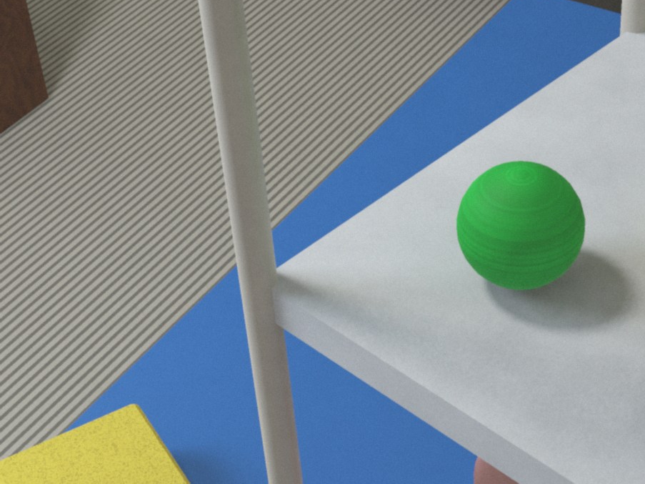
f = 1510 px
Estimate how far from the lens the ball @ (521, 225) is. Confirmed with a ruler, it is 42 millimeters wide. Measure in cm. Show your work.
Physical span ≈ 4.2 cm, as given
Edge pixels: (456, 225), (584, 225)
Span in the image = 584 − 456 = 128 px
Distance from the camera = focal length × physical span ÷ span in the image = 1510 × 4.2 ÷ 128 = 49.5 cm
